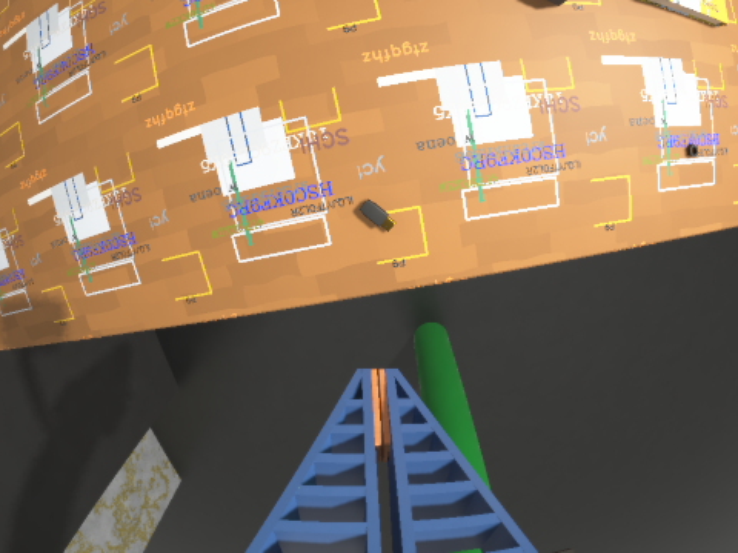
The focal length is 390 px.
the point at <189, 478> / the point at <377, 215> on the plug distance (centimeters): 146.6
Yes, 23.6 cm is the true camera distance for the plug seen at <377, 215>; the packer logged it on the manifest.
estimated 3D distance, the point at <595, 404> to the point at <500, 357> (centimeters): 39.3
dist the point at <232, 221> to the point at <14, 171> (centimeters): 22.5
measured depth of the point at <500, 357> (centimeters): 96
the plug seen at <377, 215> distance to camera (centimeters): 23.6
